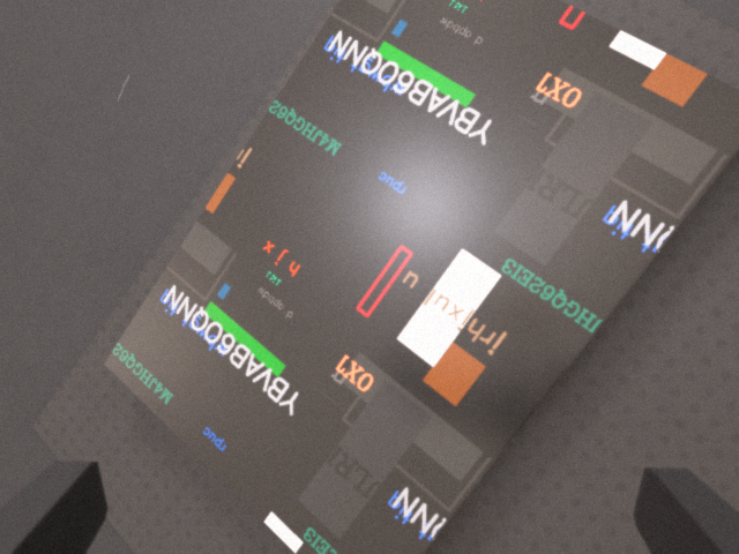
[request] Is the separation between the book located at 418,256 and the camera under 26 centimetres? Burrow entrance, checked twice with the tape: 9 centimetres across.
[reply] yes
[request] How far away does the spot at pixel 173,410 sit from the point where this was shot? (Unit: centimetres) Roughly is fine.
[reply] about 22 centimetres
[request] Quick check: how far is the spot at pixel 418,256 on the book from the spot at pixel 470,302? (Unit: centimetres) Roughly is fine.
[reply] about 3 centimetres
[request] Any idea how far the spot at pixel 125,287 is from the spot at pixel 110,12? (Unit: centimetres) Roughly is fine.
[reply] about 16 centimetres
